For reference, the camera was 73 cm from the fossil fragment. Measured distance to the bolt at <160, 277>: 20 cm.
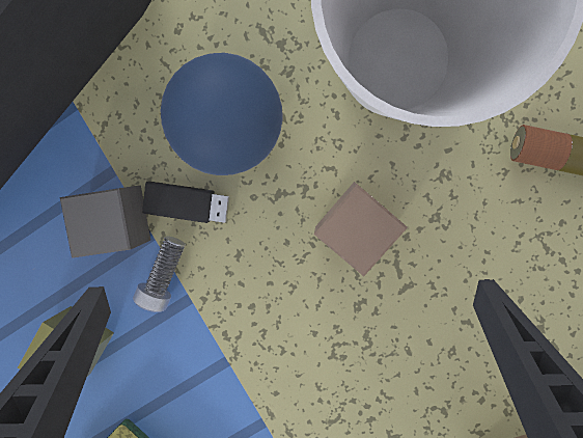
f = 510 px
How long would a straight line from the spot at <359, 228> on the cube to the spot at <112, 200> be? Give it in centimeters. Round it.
9 cm

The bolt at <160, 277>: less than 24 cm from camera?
Yes

